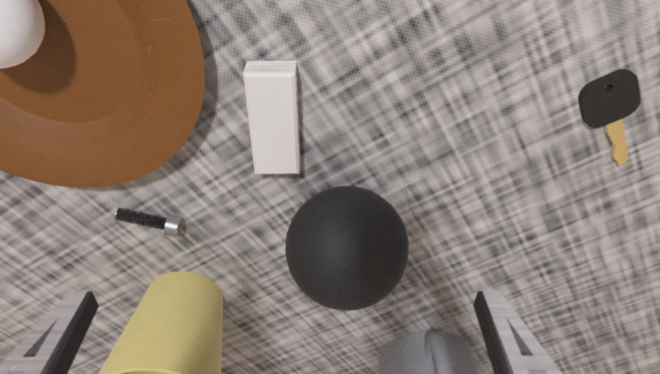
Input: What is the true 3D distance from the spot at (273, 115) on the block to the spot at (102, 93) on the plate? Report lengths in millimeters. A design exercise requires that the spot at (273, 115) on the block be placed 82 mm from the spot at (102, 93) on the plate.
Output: ~85 mm.
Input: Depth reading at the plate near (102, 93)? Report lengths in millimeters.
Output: ~222 mm.
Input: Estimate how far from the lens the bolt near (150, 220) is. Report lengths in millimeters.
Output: ~266 mm.
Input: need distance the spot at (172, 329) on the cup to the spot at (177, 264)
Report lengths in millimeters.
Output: ~51 mm.
